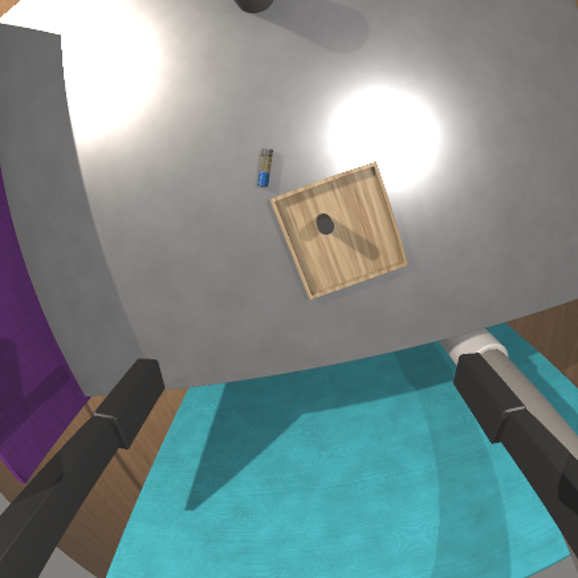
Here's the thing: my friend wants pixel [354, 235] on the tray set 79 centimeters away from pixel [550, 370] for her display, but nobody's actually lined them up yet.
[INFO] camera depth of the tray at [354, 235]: 43 centimeters
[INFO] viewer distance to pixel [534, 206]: 39.8 centimeters
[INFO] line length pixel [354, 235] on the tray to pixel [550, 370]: 74.1 centimeters
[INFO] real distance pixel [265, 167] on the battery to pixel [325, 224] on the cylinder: 10.9 centimeters
